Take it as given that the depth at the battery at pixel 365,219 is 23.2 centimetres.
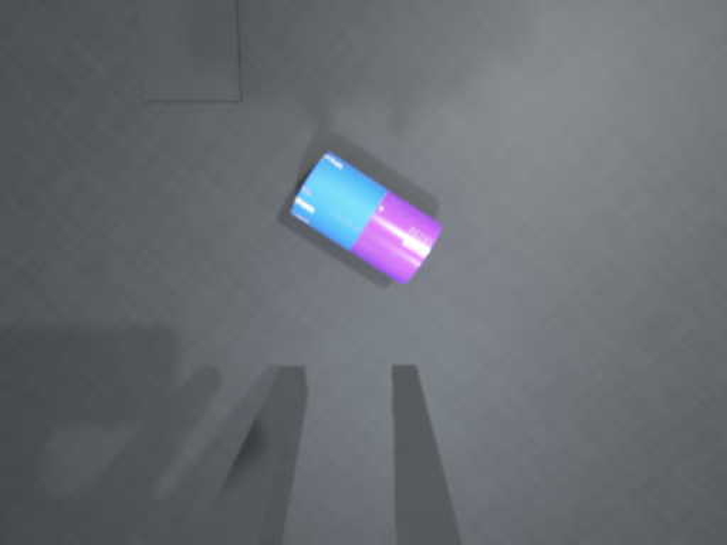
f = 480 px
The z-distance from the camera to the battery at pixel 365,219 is 23.2 centimetres.
